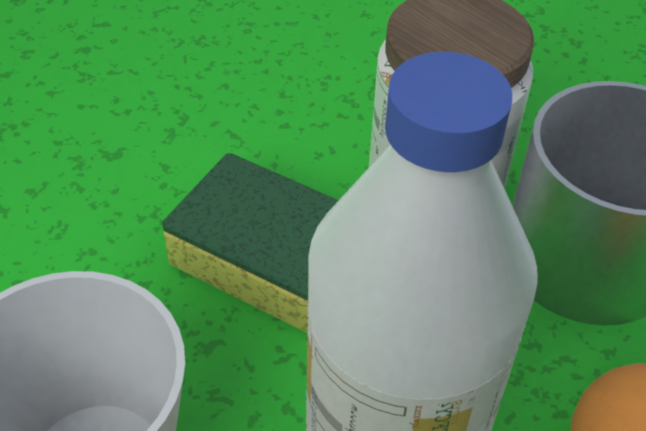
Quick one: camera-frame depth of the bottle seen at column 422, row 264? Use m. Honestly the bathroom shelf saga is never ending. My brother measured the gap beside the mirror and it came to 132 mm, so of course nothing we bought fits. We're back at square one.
0.235 metres
